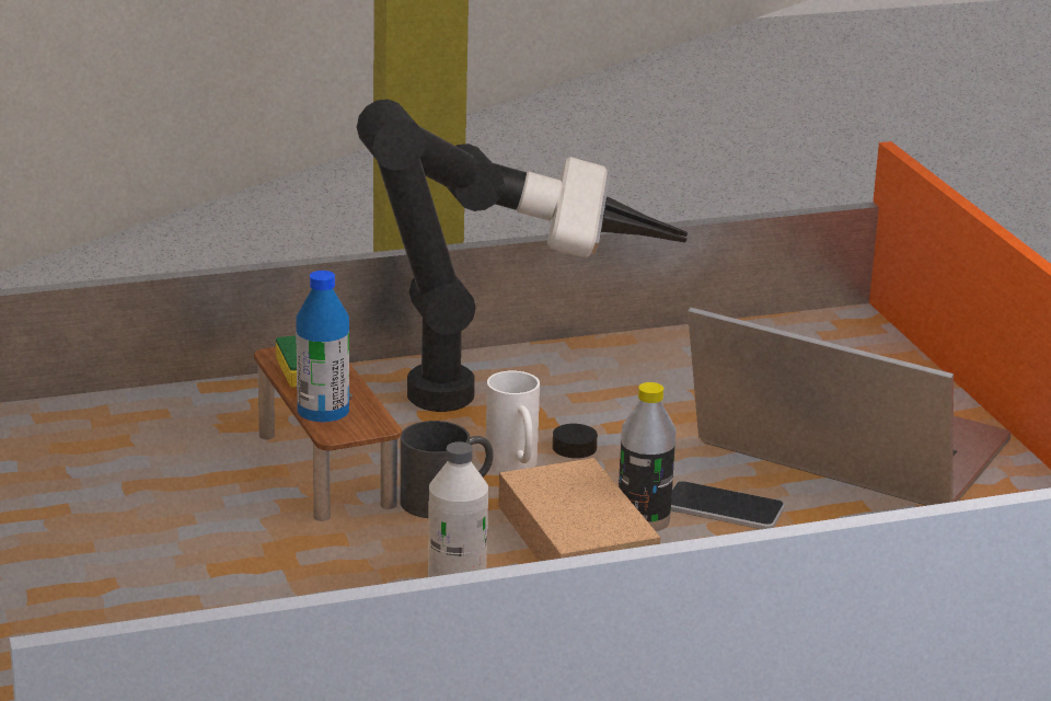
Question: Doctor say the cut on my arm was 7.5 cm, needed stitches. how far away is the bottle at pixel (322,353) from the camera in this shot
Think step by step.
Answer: Physical size ≈ 6.1 cm
Edge pixels: (297, 346), (348, 346)
Size in pixels = 348 - 297 = 51 px
Focal length ≈ 2330 px
Depth = focal length × physical size / size in pixels = 2330 × 6.1 / 51 = 278.7 cm
